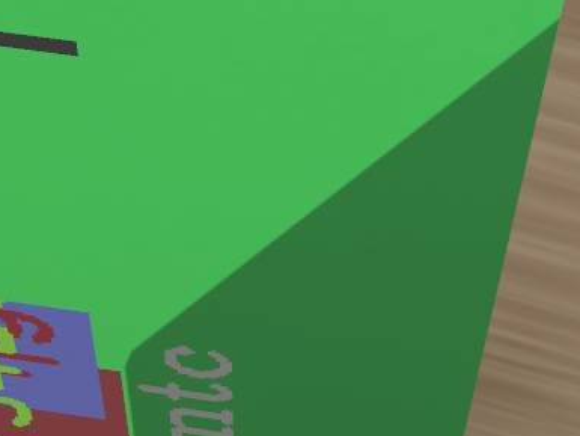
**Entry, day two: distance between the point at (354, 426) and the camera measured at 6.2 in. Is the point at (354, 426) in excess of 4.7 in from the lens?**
Yes

